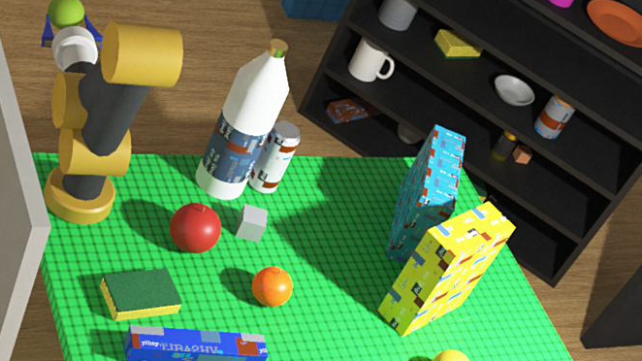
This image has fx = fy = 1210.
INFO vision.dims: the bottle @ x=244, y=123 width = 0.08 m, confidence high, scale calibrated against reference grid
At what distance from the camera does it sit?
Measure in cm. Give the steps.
True span = 8.0 cm, as given
Edges: (223, 108), (271, 128)
Span in pixels = √((271 - 223)² + (128 - 108)²) = 52 px
Distance = focal length · true span / span in pixels = 1210 · 8.0 / 52 = 186.2 cm
